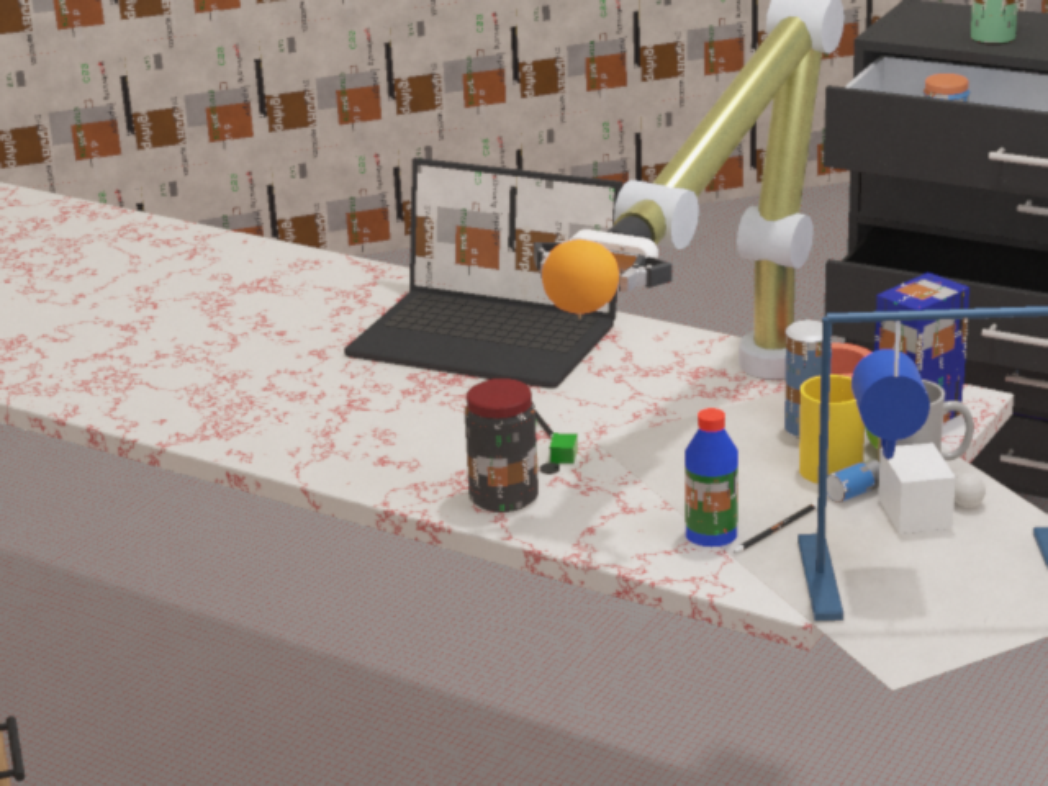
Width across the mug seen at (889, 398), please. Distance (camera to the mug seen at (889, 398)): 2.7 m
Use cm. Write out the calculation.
Depth = 270.0 cm, as given
Opposite edges: (860, 415), (924, 387)
Apparent size = sqrt((924 - 860)^2 + (415 - 387)^2) = 70 px
Focal length: about 2120 px
Physical size = depth * apparent size / focal length = 270.0 * 70 / 2120 = 8.9 cm
